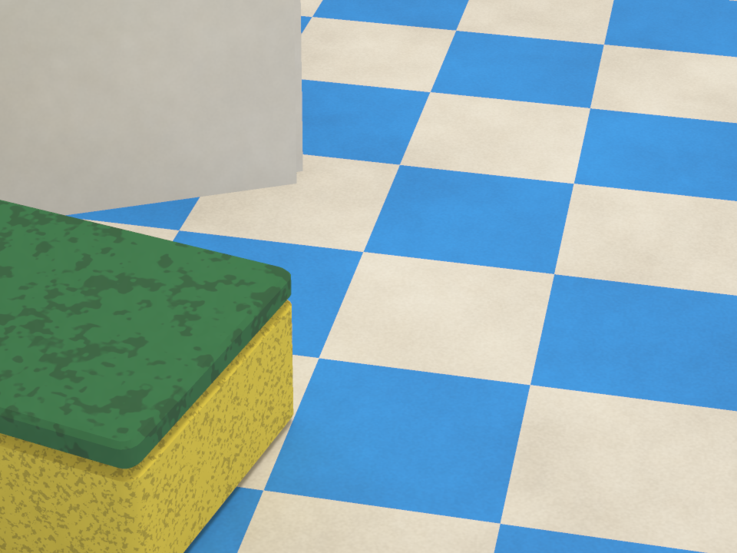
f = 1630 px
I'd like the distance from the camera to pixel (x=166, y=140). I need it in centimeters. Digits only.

42

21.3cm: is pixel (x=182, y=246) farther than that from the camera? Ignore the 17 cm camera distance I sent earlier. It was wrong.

yes

